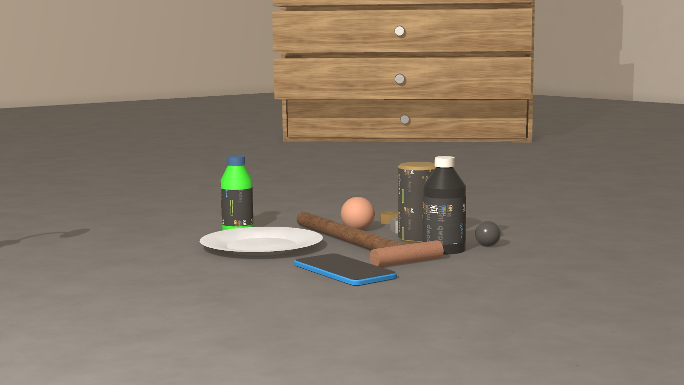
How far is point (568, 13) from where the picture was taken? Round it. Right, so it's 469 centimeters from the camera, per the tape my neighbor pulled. 469 centimeters
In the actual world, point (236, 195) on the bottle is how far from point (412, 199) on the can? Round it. 29 centimeters
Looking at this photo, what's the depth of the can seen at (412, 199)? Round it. 160 centimeters
